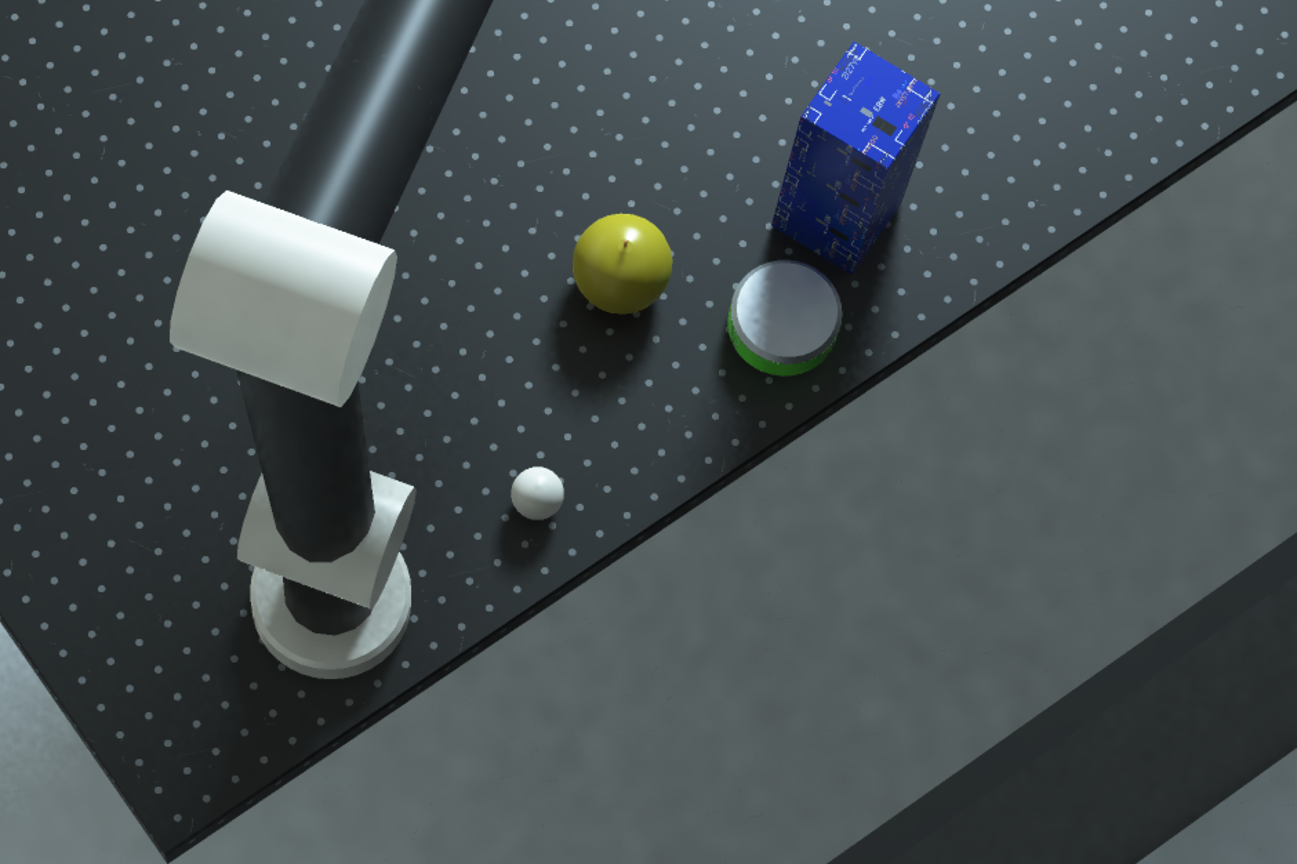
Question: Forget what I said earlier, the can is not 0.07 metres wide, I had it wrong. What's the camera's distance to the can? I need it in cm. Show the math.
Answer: Real size ≈ 8.4 cm
Edges: (731, 300), (836, 335)
Size in pixels = sqrt((836 - 731)^2 + (335 - 300)^2) = 111 px
Focal length ≈ 3430 px
Depth = focal length * real size / size in pixels = 3430 * 8.4 / 111 = 259.6 cm
